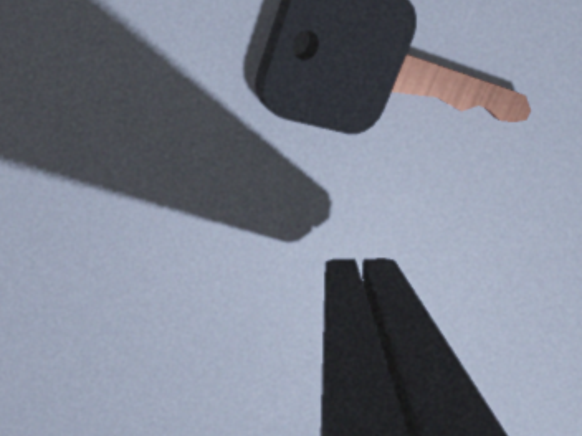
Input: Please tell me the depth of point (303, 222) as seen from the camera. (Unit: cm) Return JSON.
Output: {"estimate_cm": 10.1}
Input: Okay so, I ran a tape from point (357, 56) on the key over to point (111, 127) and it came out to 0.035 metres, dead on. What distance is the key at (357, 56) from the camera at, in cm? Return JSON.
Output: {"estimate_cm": 8.8}
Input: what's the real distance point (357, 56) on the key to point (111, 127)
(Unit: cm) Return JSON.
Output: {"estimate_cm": 3.5}
